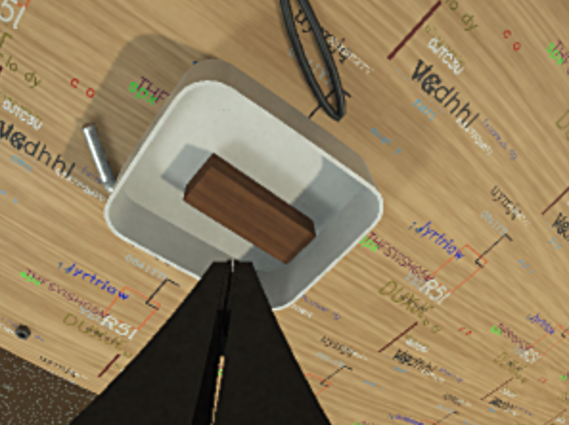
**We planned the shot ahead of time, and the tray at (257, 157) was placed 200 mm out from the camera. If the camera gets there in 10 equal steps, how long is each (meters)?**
0.02 m

